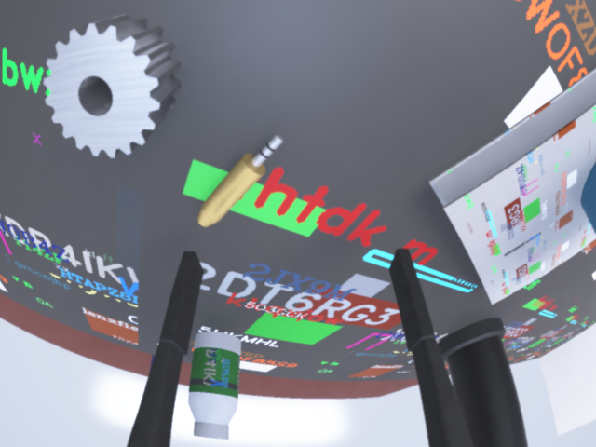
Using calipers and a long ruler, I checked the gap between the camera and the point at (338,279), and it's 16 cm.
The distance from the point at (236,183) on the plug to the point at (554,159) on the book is 13 cm.
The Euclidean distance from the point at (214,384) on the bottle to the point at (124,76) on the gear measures 21 cm.
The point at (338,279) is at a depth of 16 cm.
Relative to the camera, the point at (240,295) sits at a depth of 17 cm.
